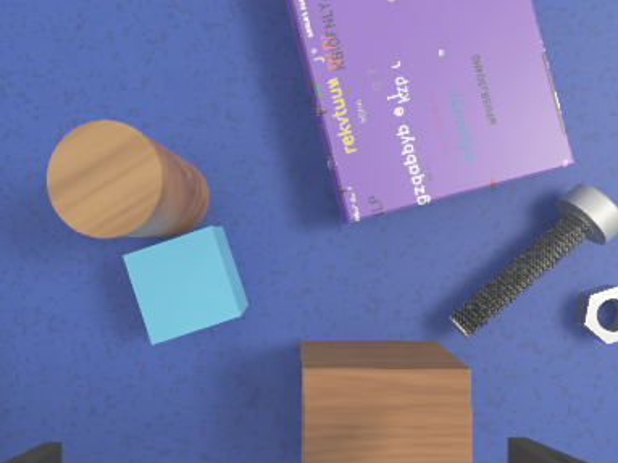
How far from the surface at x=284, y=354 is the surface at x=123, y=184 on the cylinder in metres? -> ~0.096 m
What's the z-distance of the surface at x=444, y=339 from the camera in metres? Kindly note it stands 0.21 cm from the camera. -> About 0.212 m, going by the photo. Is 0.21 cm a typo?
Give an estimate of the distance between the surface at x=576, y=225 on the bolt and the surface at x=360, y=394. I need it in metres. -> ~0.088 m
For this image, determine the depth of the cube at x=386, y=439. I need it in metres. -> ~0.166 m
